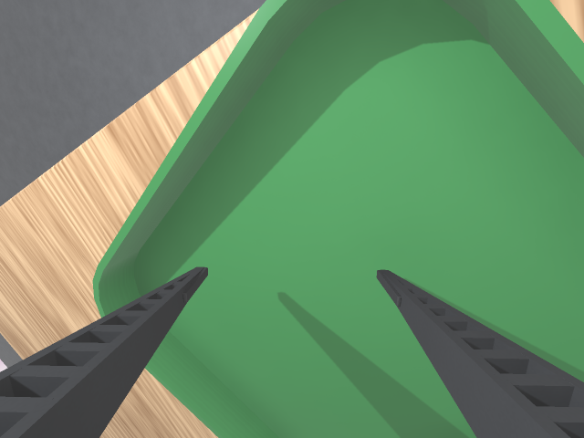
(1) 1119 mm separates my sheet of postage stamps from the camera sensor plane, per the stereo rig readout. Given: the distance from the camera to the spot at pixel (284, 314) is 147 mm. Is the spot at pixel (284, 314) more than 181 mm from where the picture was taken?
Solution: no
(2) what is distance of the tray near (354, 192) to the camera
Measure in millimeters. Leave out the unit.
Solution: 110
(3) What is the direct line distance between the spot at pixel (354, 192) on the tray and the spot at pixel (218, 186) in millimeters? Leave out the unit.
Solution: 66
